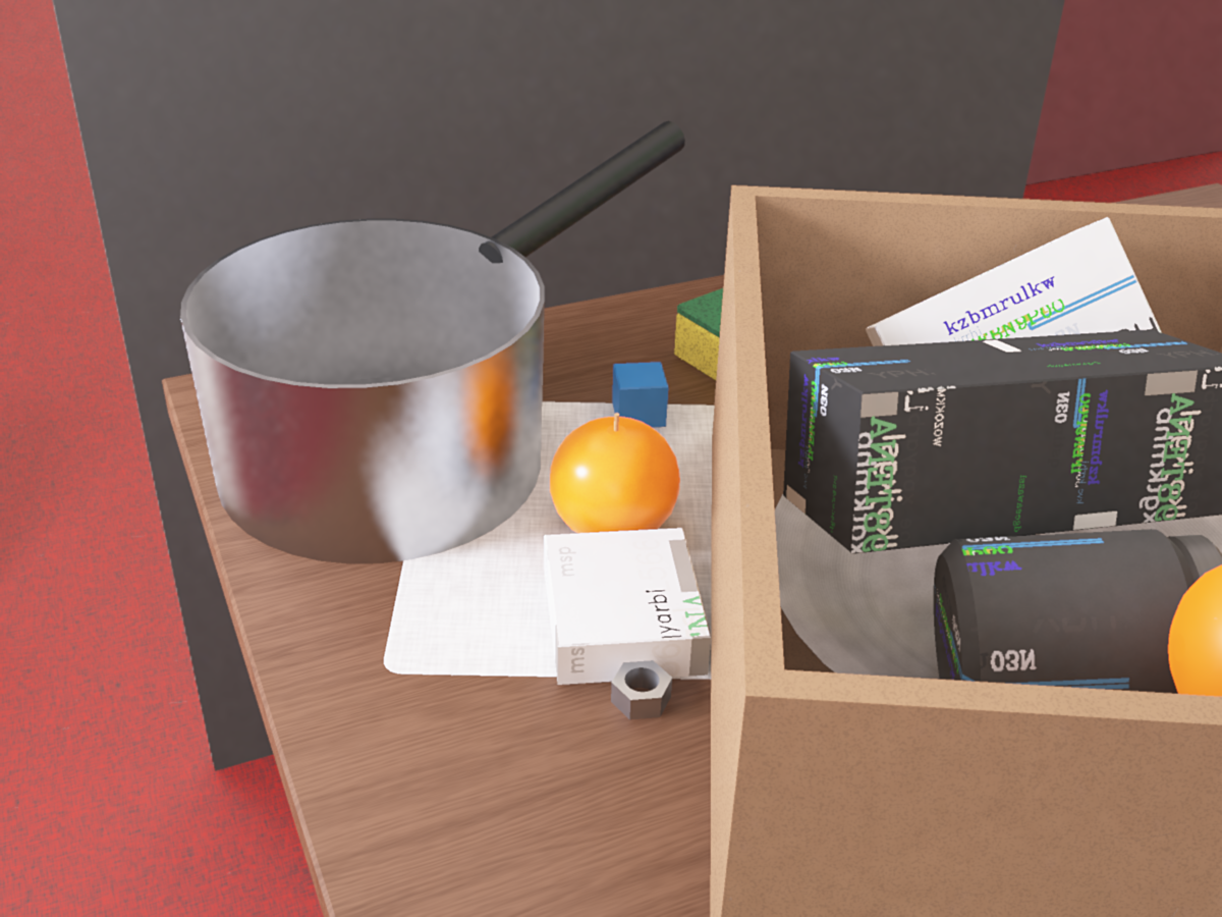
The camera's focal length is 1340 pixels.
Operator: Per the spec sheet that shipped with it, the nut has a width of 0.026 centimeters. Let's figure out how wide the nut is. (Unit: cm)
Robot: It looks closer to 2.8 centimeters, so I'd double-check that 0.026 centimeters.
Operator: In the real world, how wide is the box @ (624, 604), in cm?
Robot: roughly 7.6 centimeters
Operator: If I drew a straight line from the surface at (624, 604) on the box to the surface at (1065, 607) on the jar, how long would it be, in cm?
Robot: roughly 22.7 centimeters
